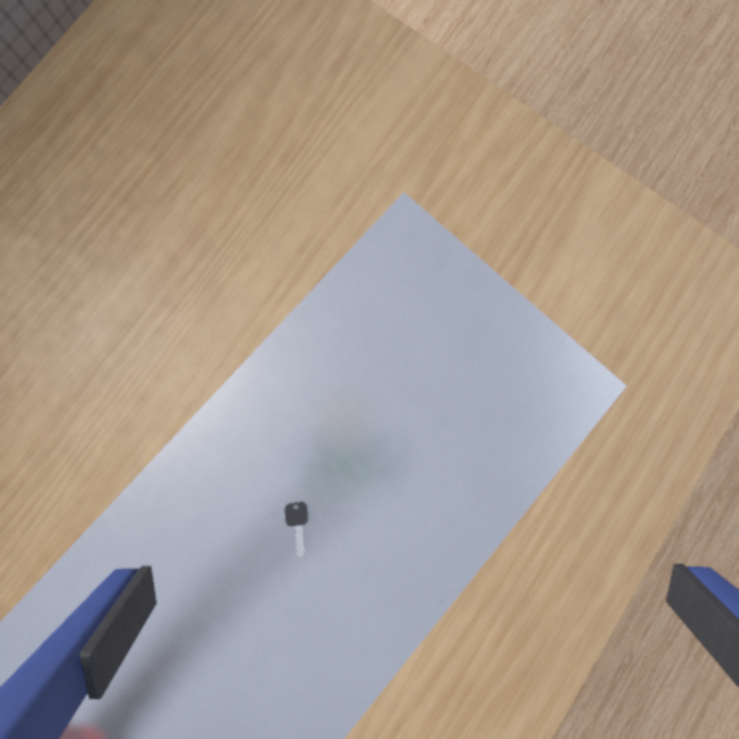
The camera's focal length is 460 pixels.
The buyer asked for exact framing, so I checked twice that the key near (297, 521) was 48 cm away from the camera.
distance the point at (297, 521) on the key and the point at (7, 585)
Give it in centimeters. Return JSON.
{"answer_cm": 30}

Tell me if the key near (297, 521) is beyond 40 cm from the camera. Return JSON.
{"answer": true}

